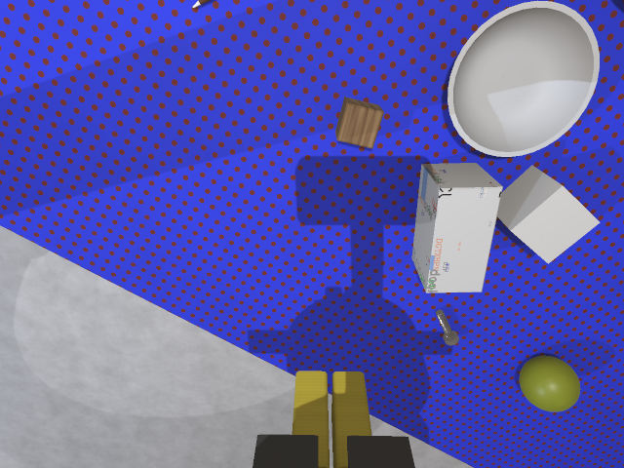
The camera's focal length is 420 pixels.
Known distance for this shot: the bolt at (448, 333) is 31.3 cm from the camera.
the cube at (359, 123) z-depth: 22.8 cm
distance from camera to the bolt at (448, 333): 31.3 cm
